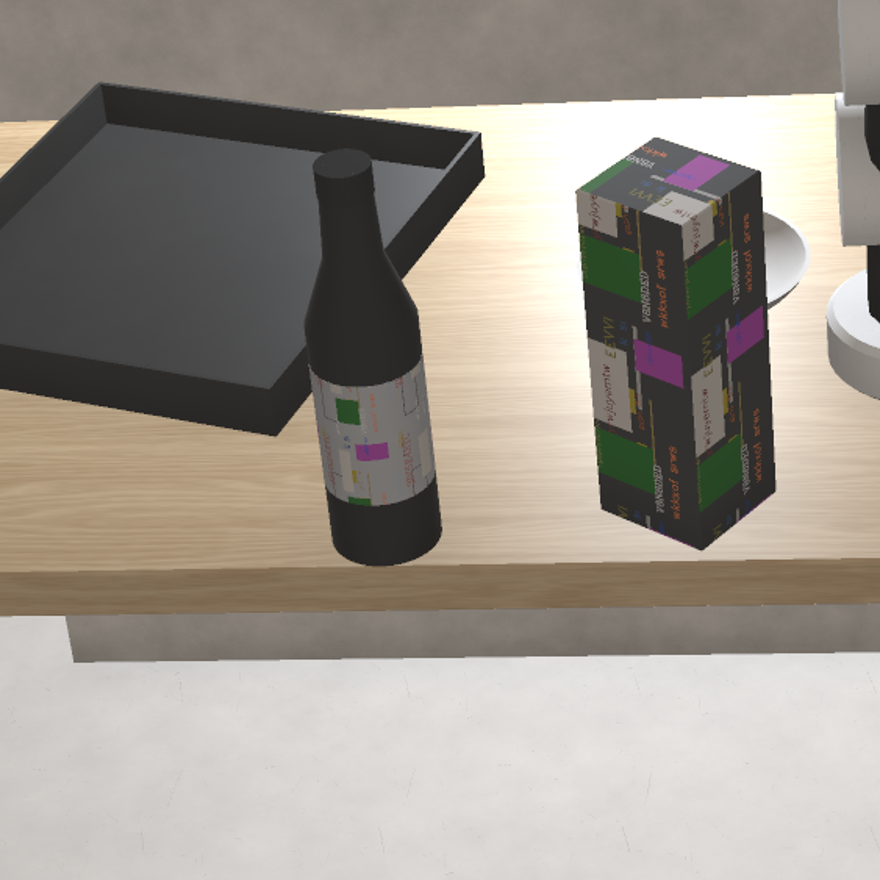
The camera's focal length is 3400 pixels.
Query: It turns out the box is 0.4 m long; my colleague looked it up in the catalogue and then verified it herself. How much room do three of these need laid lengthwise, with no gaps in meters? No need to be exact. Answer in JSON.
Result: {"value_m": 1.2}
